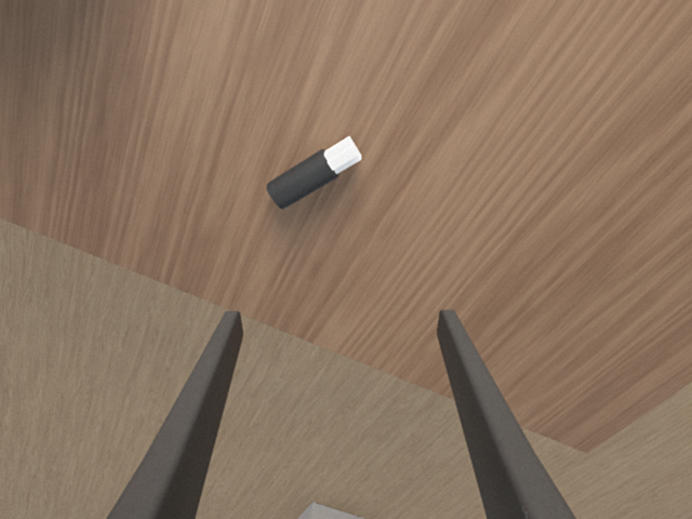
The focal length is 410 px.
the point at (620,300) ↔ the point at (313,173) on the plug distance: 0.207 m.
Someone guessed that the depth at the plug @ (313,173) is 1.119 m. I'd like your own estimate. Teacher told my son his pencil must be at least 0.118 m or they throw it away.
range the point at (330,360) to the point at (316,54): 1.06 m.
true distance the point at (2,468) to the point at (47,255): 1.135 m.
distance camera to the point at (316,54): 0.192 m.
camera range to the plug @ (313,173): 0.208 m.
